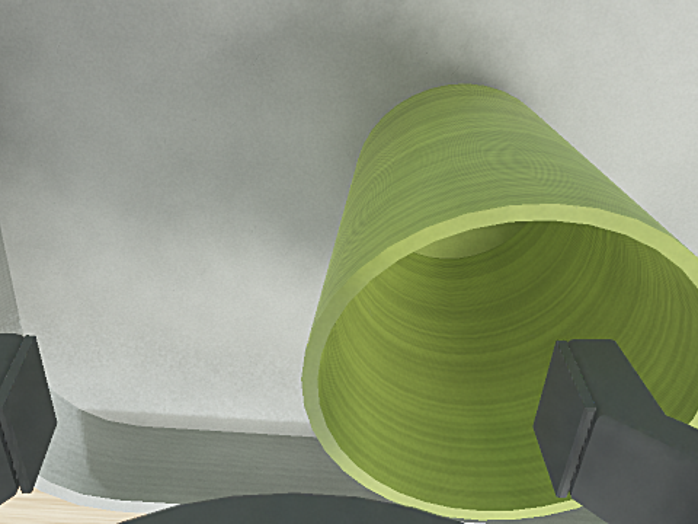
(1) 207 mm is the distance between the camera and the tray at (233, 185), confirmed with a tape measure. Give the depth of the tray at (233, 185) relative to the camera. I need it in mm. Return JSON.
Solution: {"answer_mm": 207}
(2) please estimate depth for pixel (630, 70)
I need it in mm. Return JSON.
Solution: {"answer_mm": 191}
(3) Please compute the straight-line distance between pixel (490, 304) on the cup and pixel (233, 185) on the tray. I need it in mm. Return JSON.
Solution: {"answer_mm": 78}
